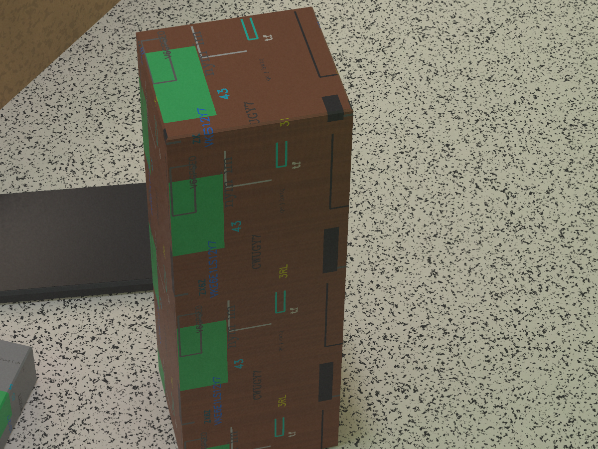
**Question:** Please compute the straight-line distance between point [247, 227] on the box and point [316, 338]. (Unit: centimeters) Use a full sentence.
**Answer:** The direct distance between point [247, 227] on the box and point [316, 338] works out to 8.1 cm.

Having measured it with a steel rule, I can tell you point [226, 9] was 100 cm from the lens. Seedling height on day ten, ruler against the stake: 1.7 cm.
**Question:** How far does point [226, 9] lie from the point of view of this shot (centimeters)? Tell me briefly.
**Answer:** The camera is separated from point [226, 9] by 100 cm.

